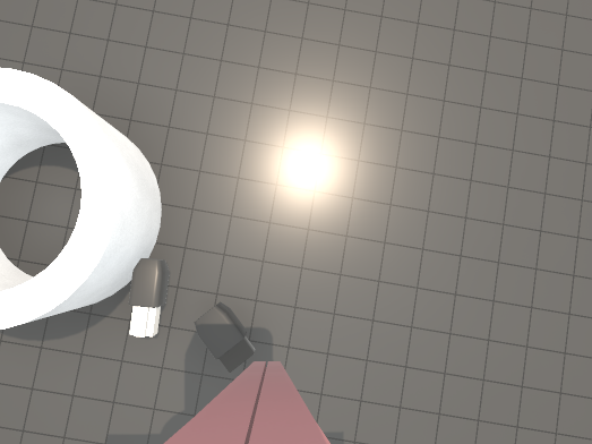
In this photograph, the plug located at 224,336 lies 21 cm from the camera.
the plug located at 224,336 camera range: 21 cm
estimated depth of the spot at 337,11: 26 cm
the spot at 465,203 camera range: 25 cm
